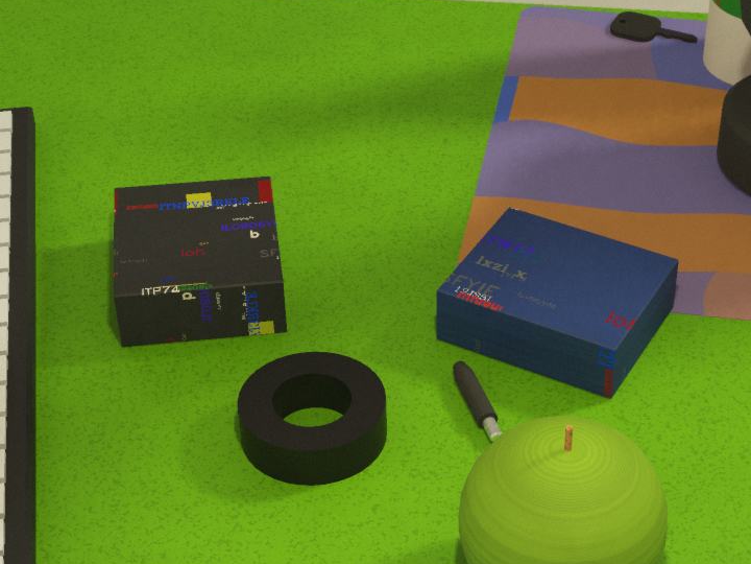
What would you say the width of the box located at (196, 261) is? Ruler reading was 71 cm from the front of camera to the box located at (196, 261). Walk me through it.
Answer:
Distance = 71.0 cm, as given
Edge pixels: (113, 268), (278, 254)
Size in the image = sqrt((278 - 113)^2 + (268 - 254)^2) = 166 px
Focal length: about 1650 px
Real size = distance * size in the image / focal length = 71.0 * 166 / 1650 = 7.1 cm
